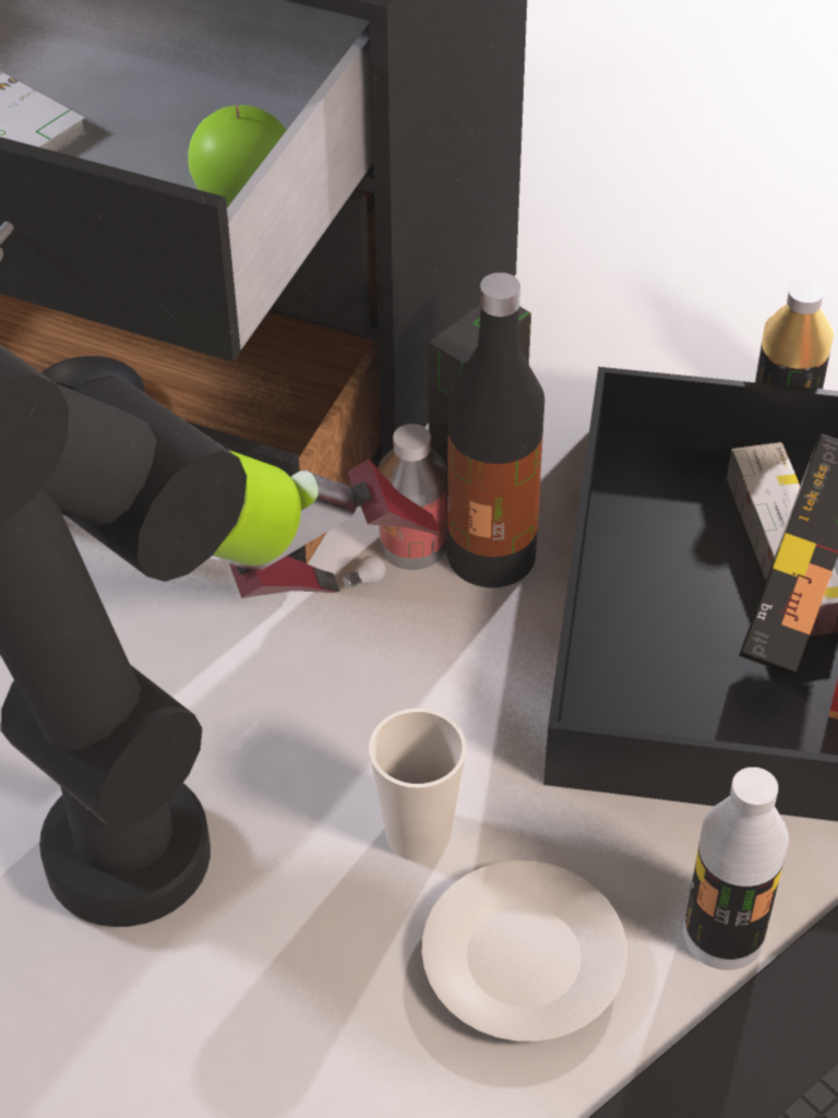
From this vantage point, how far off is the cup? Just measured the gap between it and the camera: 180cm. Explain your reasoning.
Depth = 180.0 cm (given)
No estimate is needed, so the answer is 180.0 cm.
